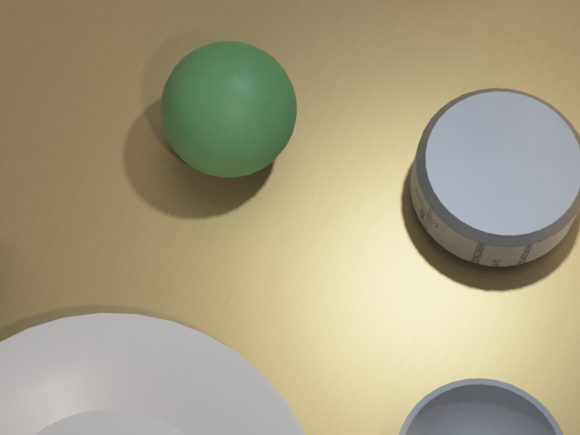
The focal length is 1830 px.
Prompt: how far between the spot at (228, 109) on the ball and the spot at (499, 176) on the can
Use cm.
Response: As the crow flies, the spot at (228, 109) on the ball to the spot at (499, 176) on the can is 13.6 cm.

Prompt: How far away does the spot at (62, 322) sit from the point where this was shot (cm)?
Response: The camera is separated from the spot at (62, 322) by 86.4 cm.

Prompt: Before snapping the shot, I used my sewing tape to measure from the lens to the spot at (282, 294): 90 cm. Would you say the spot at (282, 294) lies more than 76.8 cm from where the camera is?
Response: Yes.

